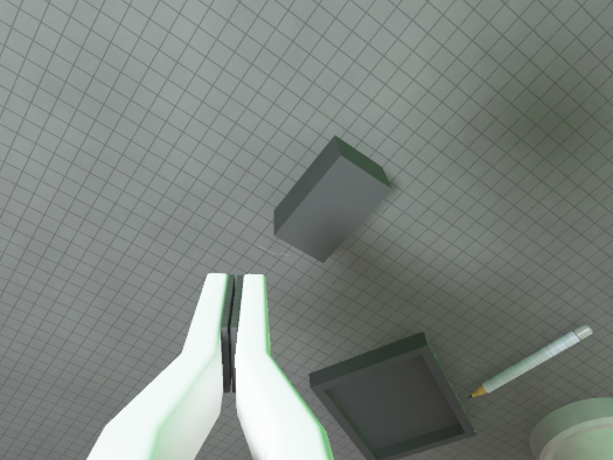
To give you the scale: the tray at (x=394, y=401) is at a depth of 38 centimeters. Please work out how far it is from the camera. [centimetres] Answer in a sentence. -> Along the camera's viewing axis, the tray at (x=394, y=401) is 38 centimeters out.
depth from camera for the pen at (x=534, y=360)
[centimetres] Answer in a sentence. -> Relative to the camera, the pen at (x=534, y=360) sits at a depth of 35.7 centimeters.
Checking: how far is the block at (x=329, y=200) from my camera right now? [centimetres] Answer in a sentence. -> The depth of the block at (x=329, y=200) is 24.7 centimeters.
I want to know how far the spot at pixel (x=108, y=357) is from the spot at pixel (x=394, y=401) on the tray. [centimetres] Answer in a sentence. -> Going straight from the spot at pixel (x=394, y=401) on the tray to the spot at pixel (x=108, y=357) covers 21.9 centimeters.
